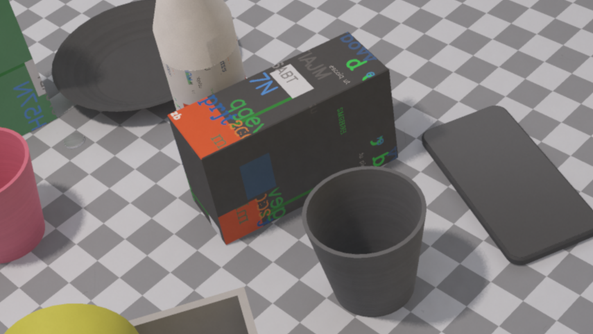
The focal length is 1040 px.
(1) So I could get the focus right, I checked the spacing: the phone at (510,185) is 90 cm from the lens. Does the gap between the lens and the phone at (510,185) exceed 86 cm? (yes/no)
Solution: Yes
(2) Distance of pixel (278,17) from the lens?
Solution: ~114 cm
